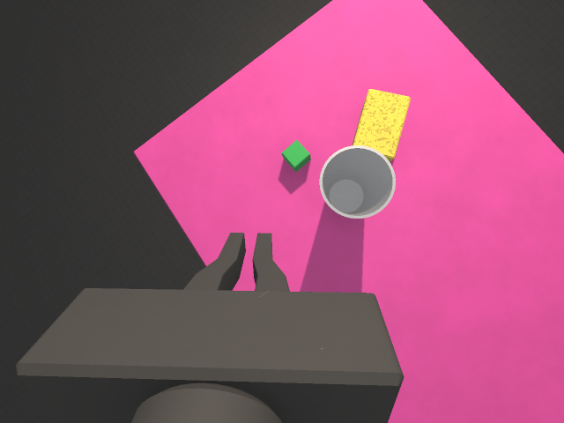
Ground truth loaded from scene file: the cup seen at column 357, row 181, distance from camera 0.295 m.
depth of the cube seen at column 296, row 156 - 0.29 m
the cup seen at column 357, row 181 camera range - 0.295 m
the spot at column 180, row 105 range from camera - 1.096 m
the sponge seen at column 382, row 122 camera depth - 0.274 m
